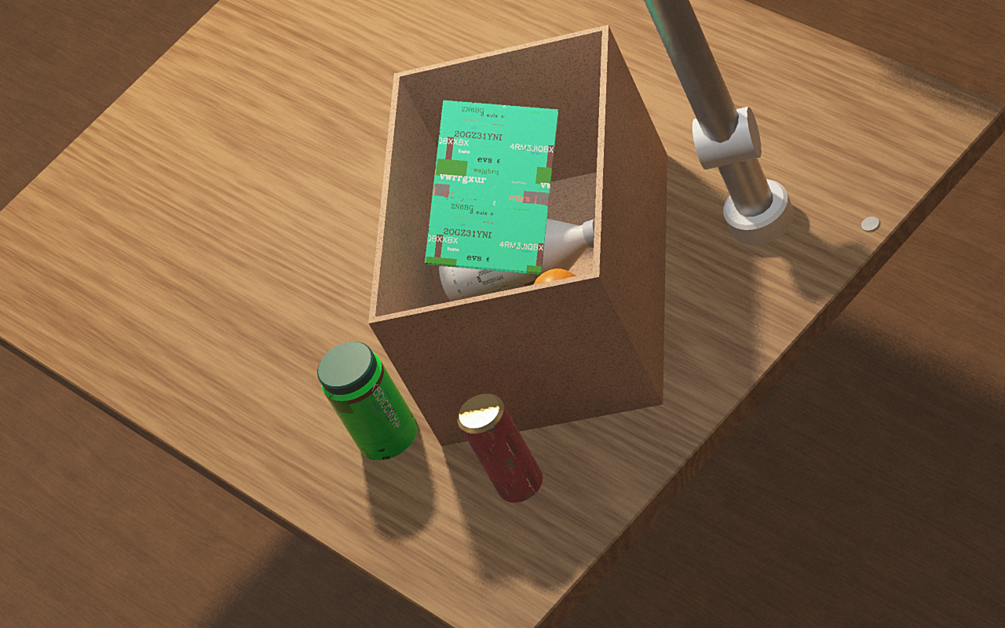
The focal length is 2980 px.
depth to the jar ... 3.3 m
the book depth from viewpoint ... 3.3 m
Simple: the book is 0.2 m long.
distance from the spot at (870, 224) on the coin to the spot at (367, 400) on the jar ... 0.6 m
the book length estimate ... 0.2 m
